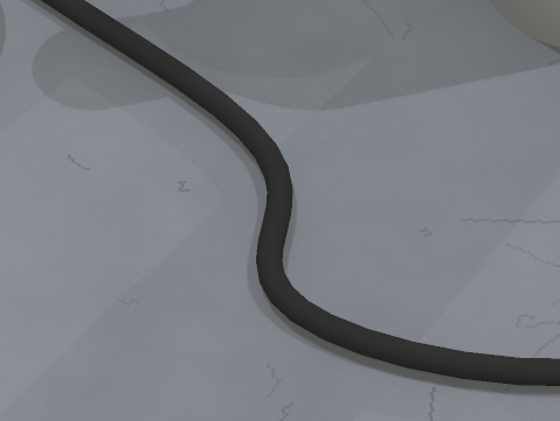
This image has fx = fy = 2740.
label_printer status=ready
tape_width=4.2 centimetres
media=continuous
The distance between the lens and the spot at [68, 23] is 74.2 centimetres.
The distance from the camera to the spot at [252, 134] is 70.4 centimetres.
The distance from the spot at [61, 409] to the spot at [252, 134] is 9.7 centimetres.
